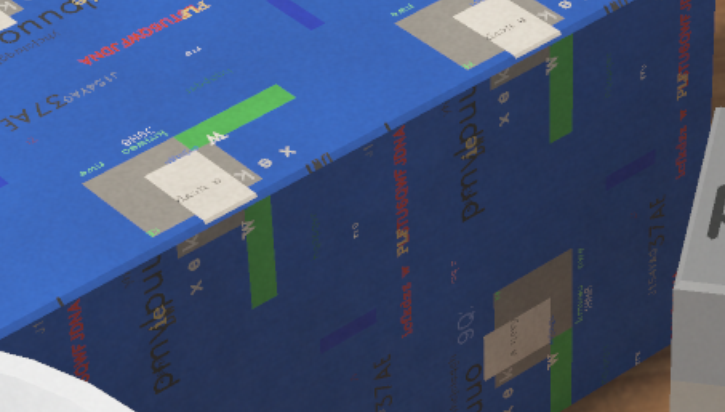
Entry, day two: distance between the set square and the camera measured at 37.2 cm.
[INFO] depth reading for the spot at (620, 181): 46.6 cm
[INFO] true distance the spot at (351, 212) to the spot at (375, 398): 3.5 cm
